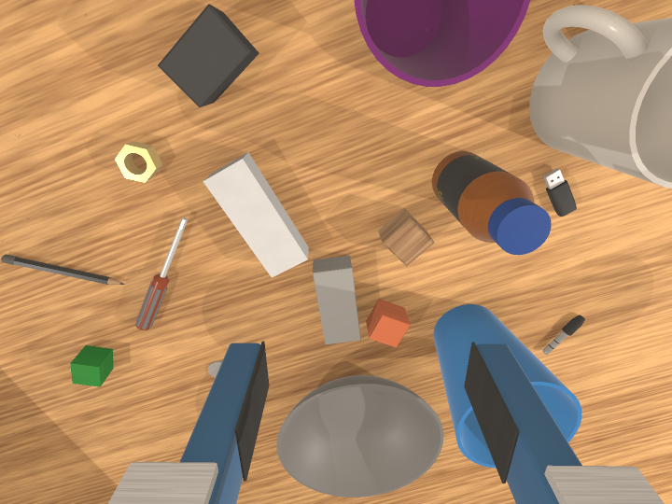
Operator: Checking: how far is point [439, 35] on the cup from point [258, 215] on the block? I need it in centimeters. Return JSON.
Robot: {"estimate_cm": 17.7}
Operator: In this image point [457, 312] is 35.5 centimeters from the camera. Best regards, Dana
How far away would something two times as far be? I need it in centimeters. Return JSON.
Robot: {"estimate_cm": 71}
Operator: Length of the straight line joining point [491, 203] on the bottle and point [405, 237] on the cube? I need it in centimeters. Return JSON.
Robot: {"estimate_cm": 8.5}
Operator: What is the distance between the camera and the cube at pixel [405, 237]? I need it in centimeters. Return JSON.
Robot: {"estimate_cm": 29.7}
